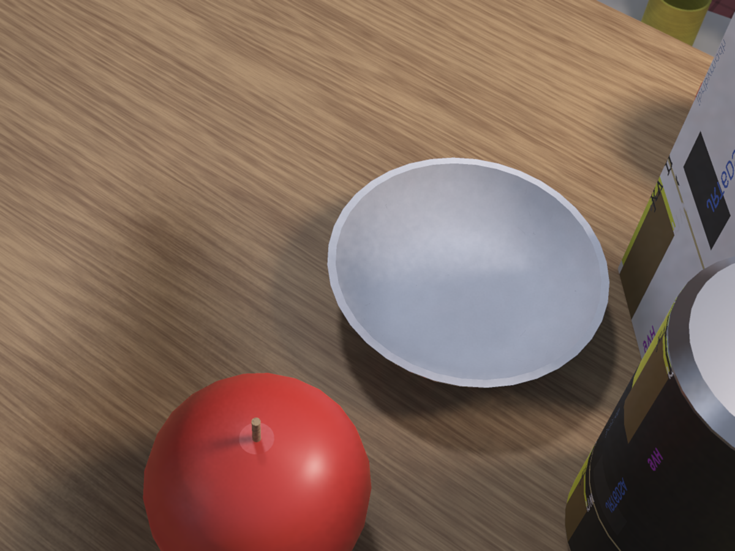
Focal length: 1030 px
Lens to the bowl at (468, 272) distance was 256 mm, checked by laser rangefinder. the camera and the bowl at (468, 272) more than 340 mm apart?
No.
